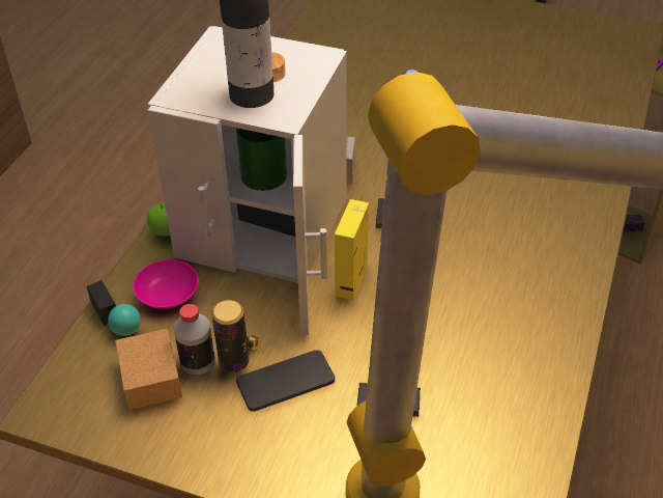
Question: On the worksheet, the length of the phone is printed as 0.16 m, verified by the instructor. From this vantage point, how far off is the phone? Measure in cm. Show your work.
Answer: Physical size ≈ 16.0 cm (given)
Edge pixels: (242, 395), (329, 365)
Size in pixels = √((329 − 242)² + (395 − 365)²) = 92 px
Focal length ≈ 940 px
Depth = focal length × physical size / size in pixels = 940 × 16.0 / 92 = 163.5 cm
